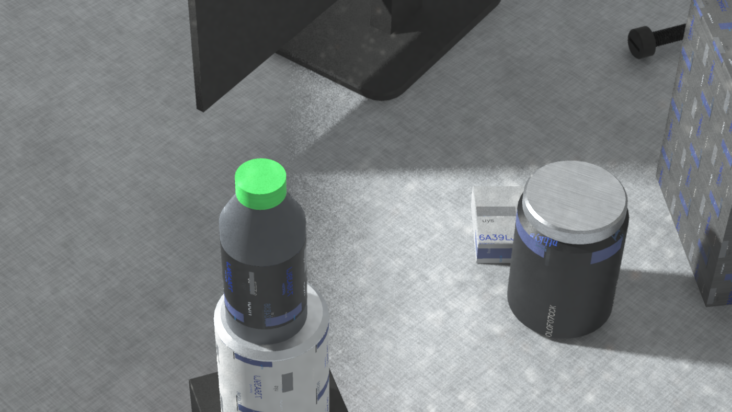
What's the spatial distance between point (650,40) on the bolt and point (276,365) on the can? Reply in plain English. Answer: The straight-line distance between point (650,40) on the bolt and point (276,365) on the can is 691 mm.
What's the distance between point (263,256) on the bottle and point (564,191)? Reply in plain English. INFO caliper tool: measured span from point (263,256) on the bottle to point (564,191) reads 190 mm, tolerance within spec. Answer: The 3D distance between point (263,256) on the bottle and point (564,191) comes to 190 mm.
